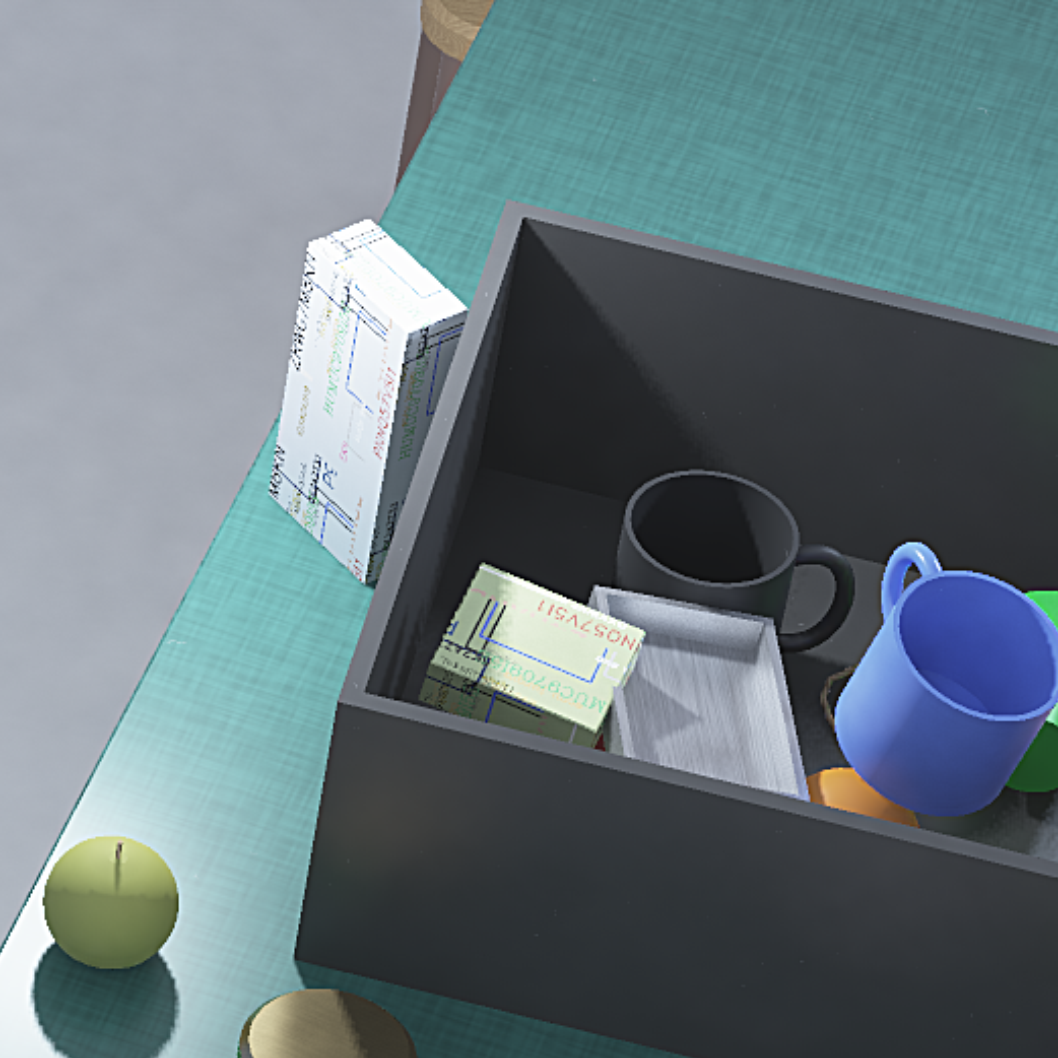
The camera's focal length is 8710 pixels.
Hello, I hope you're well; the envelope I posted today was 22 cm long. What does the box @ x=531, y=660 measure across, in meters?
approx. 0.09 m
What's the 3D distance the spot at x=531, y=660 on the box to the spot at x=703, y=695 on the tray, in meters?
approx. 0.1 m
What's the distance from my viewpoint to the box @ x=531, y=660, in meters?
approx. 4.23 m
